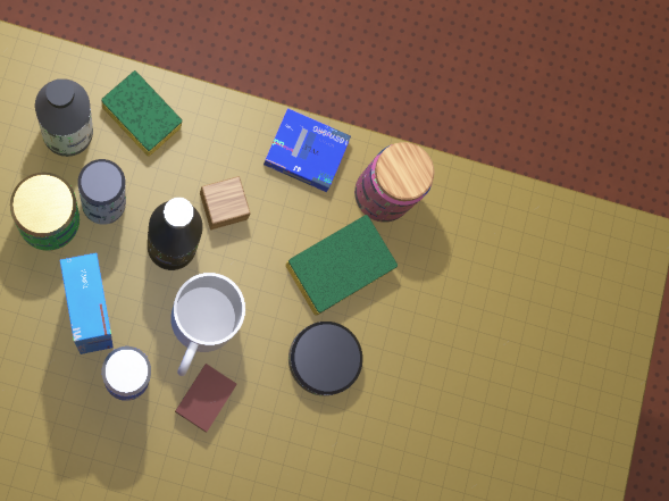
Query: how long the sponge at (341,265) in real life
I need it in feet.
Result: approximately 0.4 feet
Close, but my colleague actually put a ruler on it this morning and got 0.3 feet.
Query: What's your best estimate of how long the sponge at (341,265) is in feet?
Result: 0.3 feet
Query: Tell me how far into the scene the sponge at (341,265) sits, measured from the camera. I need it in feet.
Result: approximately 4 feet
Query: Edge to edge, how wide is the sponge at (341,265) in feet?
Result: approximately 0.2 feet
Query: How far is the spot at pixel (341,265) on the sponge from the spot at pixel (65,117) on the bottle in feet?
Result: approximately 1 foot
